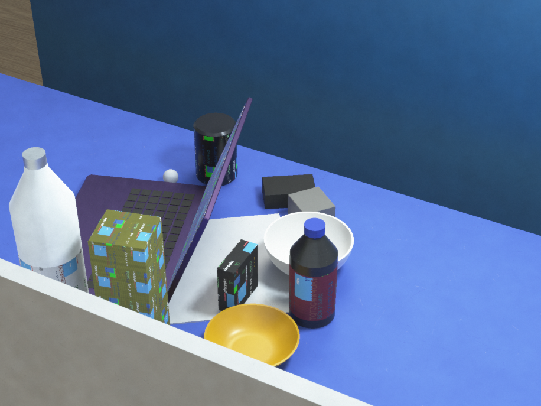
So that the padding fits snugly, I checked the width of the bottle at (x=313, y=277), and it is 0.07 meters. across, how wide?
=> 0.07 meters
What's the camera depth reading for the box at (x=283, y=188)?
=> ~1.81 meters
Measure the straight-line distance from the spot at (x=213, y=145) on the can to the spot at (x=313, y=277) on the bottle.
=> ~0.41 meters
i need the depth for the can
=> ~1.82 meters
